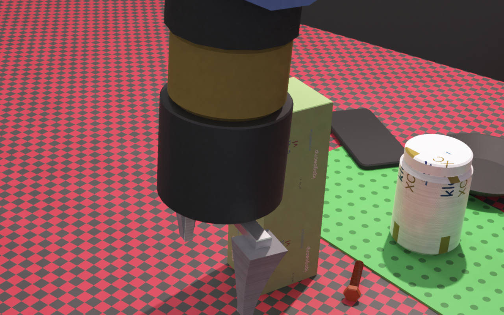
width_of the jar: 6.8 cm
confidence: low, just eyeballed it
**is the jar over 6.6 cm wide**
Yes.

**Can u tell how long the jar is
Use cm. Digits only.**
13.4

